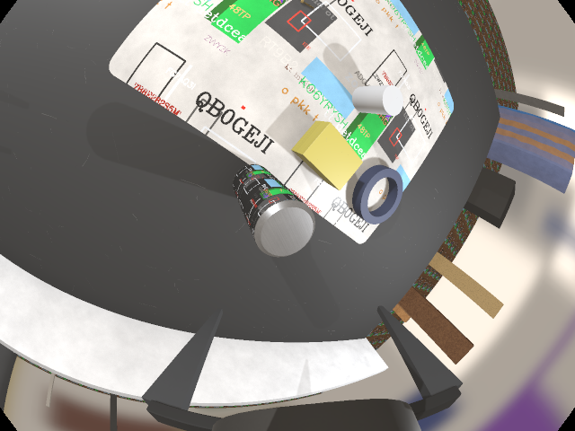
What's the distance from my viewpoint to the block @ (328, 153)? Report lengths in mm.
262
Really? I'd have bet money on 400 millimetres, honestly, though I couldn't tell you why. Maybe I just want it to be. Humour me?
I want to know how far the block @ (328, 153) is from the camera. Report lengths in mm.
262
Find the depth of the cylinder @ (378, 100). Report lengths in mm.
230
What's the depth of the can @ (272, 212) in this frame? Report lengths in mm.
159
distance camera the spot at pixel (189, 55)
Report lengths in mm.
181
